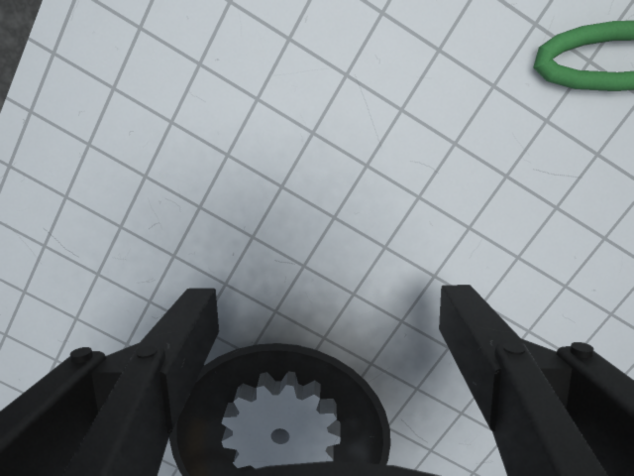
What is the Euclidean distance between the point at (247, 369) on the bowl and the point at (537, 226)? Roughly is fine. 13 centimeters or so.
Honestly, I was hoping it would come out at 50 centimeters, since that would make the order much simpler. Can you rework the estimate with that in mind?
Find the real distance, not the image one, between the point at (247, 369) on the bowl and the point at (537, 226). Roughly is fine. ~13 centimeters
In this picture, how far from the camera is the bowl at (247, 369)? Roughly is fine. Roughly 20 centimeters from the viewpoint.
